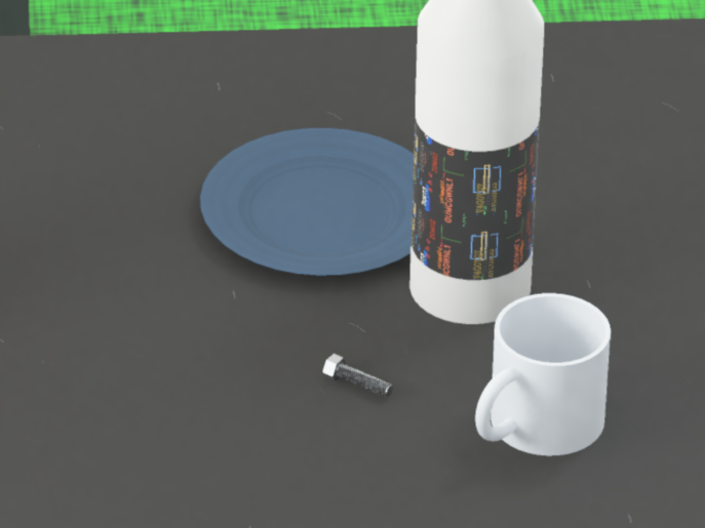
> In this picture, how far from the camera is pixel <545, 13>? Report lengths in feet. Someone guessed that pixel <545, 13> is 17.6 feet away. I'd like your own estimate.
16.1 feet.
